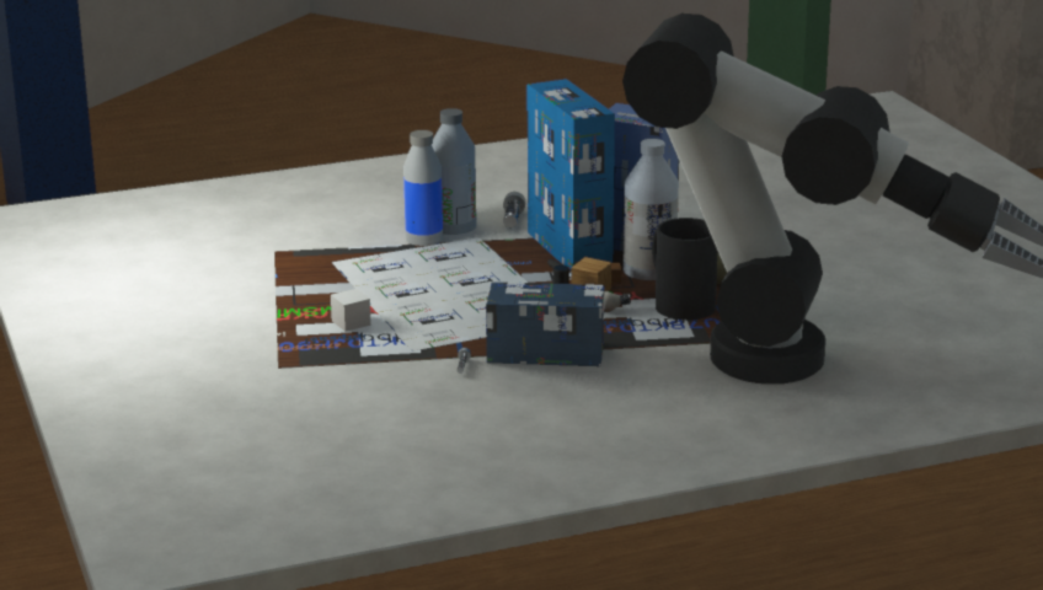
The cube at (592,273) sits 2.62 metres from the camera.
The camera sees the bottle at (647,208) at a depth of 2.65 metres.
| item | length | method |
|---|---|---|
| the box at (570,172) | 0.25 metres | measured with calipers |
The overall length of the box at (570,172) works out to 0.25 metres.
